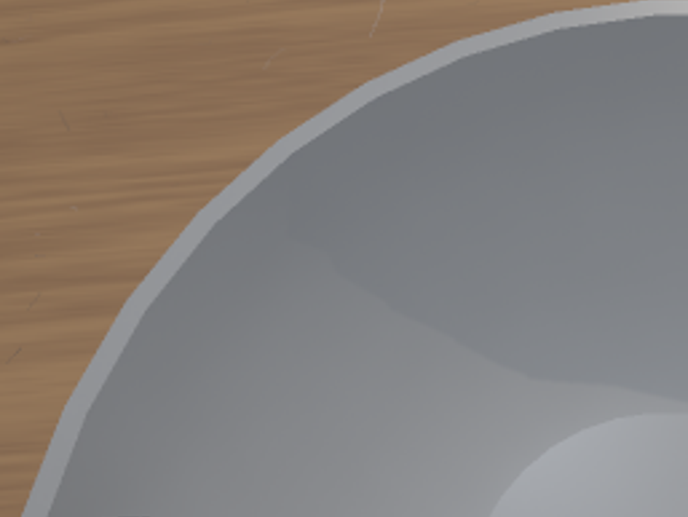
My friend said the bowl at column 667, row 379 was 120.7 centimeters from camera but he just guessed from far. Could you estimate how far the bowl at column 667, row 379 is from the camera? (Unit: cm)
14.1
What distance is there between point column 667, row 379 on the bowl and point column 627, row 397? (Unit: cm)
0.8
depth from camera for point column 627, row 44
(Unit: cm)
12.4
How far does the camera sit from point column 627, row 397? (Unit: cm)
14.1
